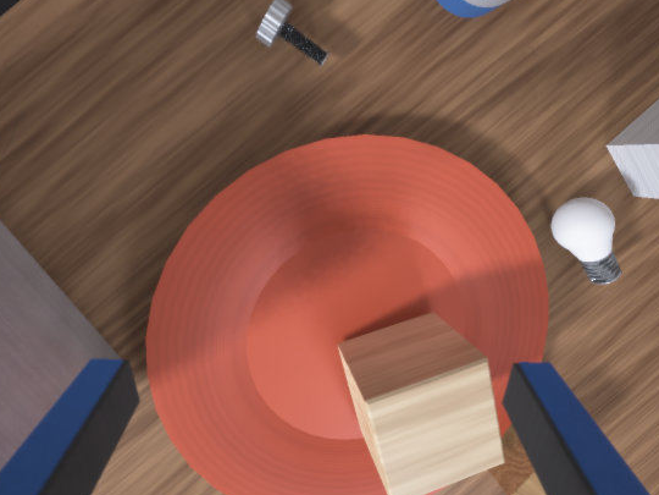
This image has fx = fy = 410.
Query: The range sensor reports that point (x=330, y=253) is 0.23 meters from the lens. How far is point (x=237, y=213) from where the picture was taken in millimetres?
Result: About 206 millimeters
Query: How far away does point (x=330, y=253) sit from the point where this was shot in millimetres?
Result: 230 millimeters
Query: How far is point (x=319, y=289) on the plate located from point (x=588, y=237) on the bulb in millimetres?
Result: About 156 millimeters
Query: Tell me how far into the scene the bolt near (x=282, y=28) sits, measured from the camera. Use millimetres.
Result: About 192 millimeters
